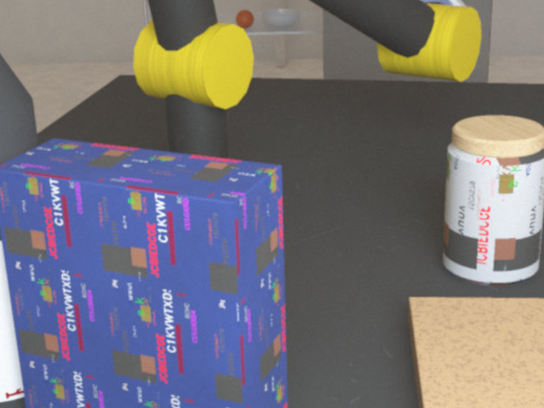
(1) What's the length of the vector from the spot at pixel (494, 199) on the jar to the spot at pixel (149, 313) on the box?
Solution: ~38.6cm
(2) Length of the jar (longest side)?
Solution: ~14.9cm
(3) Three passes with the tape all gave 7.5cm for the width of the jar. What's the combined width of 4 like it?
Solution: 30cm
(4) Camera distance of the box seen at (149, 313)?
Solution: ~52.7cm
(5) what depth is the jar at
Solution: ~76.7cm
